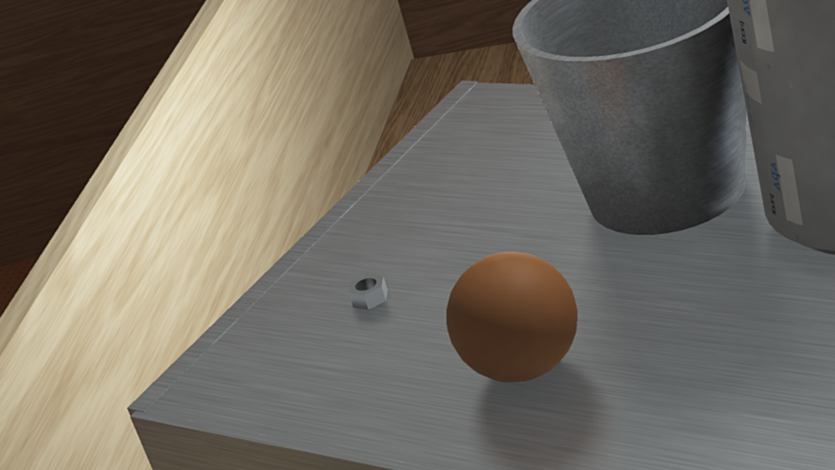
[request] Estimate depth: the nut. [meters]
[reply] 0.63 metres
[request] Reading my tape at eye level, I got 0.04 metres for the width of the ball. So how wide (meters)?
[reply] 0.04 metres
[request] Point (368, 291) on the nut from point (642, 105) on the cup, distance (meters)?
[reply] 0.12 metres
